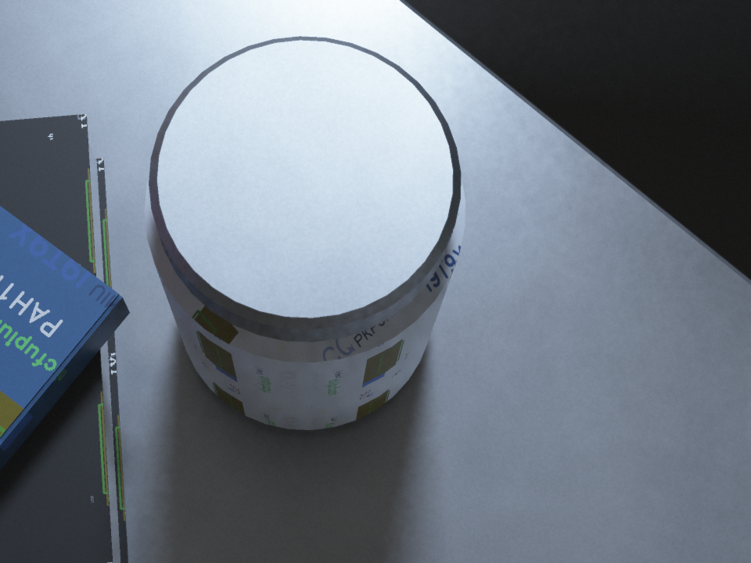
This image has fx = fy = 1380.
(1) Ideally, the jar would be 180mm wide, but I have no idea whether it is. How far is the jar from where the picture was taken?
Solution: Along the camera's viewing axis, the jar is 290mm out.
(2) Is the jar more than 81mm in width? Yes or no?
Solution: no
